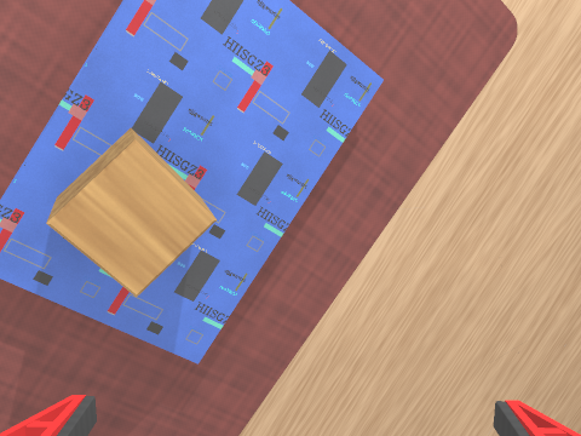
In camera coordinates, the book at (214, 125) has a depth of 284 millimetres.
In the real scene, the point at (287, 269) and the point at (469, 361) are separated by 189 millimetres, point to point.
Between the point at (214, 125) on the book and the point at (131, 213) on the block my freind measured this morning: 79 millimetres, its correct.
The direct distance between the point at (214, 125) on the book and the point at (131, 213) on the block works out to 79 millimetres.
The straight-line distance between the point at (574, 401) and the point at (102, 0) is 515 millimetres.
